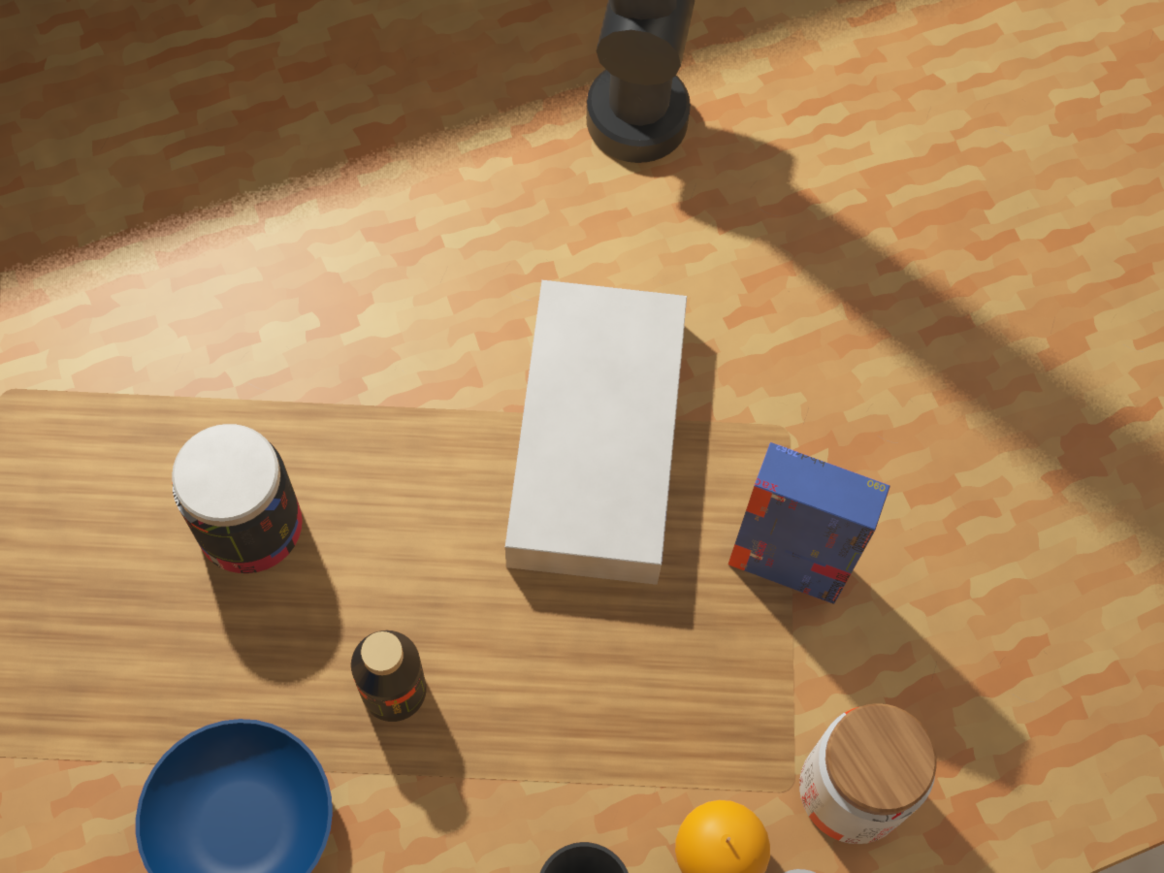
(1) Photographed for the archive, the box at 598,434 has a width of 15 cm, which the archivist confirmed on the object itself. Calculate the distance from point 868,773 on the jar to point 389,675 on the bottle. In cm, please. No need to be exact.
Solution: Around 43 cm.
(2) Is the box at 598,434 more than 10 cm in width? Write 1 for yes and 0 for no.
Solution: 1
